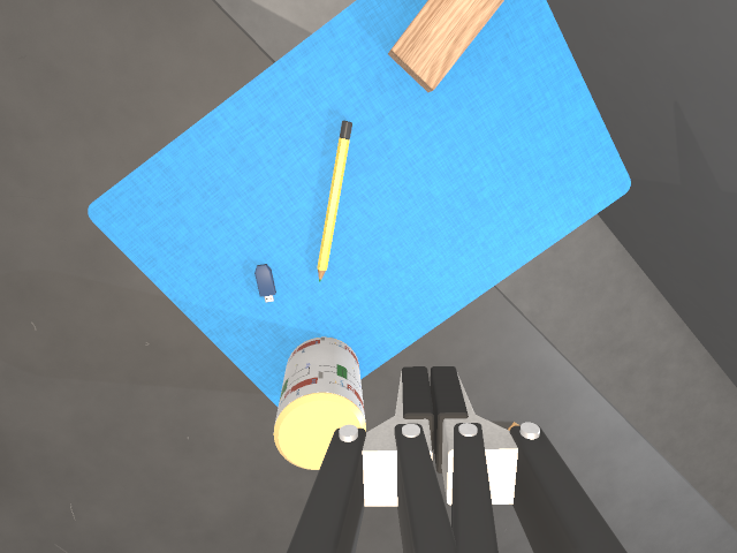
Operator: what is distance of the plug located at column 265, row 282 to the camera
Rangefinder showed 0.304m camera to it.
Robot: 0.304m
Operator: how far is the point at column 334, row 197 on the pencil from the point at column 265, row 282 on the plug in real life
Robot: 0.075m
